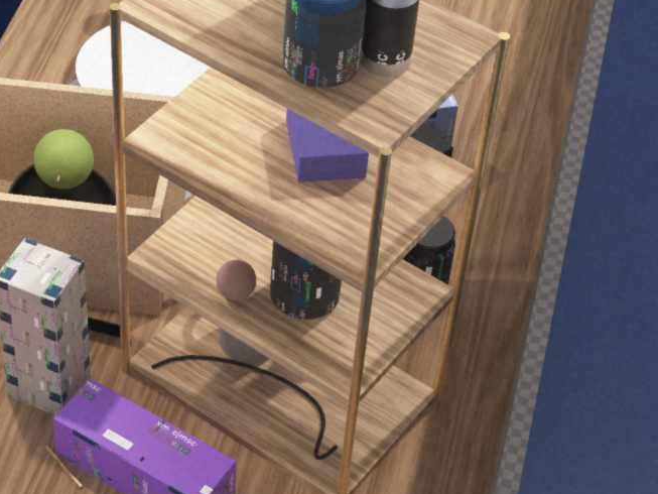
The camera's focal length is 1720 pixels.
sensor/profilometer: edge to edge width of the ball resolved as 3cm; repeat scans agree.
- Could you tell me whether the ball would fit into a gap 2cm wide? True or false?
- False
